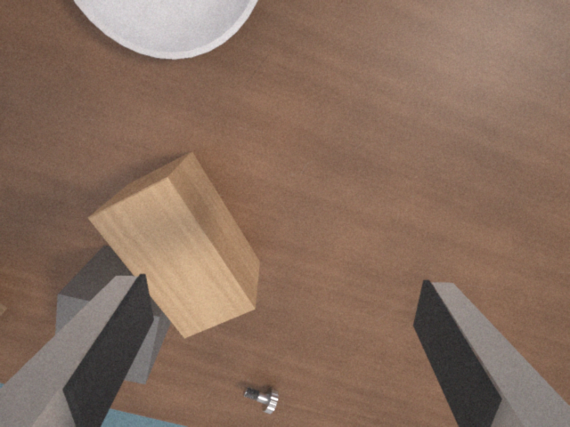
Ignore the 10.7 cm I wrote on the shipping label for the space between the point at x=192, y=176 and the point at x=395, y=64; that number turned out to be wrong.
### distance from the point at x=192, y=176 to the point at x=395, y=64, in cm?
13.2

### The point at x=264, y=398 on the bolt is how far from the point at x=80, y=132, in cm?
24

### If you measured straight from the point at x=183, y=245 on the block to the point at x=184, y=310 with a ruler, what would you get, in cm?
4.2

